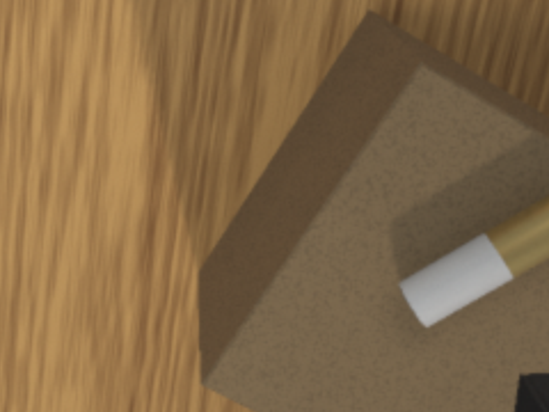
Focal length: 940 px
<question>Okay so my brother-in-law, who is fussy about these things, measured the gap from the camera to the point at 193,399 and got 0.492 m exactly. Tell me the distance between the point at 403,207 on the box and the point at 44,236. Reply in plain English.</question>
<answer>0.188 m</answer>
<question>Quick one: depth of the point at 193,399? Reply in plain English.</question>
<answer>You said it's 0.492 m.</answer>
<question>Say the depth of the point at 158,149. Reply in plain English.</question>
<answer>The depth is 0.439 m.</answer>
